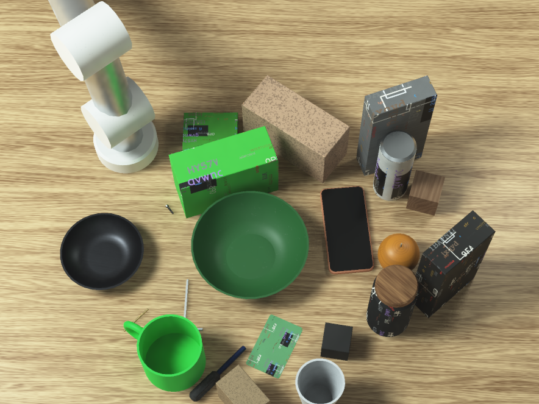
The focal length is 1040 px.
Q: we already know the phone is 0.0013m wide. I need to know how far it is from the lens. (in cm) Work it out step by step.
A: 0.0013m can't be right, so I'll go by the picture.
Actual size ≈ 6.8 cm
Edges: (324, 232), (369, 227)
Size in pixels = √((369 - 324)² + (232 - 227)²) = 45 px
Depth = focal length × actual size / size in pixels = 1040 × 6.8 / 45 = 157.2 cm
